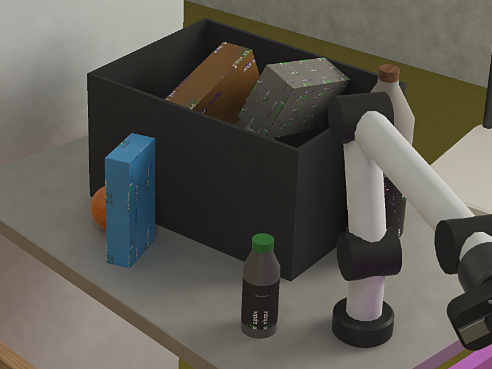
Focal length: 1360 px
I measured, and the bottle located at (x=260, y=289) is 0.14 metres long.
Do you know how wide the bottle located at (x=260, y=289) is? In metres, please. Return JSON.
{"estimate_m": 0.05}

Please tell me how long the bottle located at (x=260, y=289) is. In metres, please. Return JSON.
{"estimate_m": 0.14}

